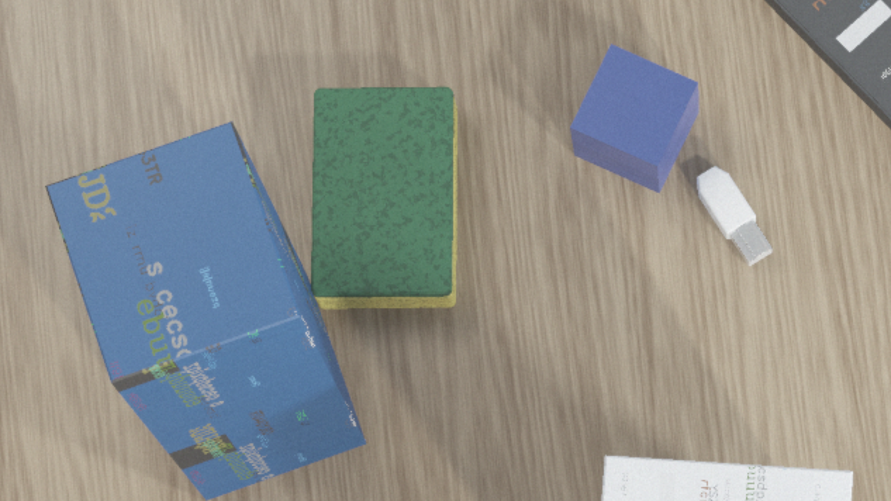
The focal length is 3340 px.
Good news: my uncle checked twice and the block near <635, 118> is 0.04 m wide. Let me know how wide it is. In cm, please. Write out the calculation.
Physical size = 4.0 cm (given)
Answer: 4.0 cm
